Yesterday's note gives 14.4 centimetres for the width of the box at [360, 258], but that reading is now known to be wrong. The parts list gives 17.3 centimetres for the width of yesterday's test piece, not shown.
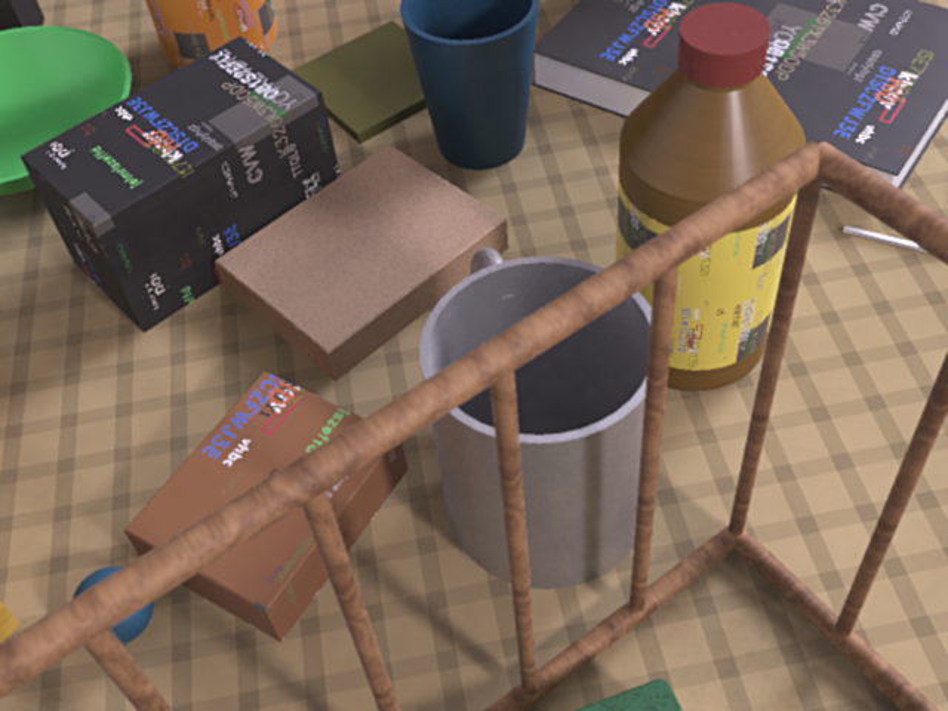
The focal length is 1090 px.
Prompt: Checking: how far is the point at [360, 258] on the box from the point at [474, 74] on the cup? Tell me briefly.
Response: The distance is about 10.2 centimetres.

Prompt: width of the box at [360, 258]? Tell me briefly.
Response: That'd be about 11.2 centimetres.

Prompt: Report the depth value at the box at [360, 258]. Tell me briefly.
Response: I'd say 50.3 centimetres.

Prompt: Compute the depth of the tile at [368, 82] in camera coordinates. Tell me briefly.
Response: Depth: 61.1 centimetres.

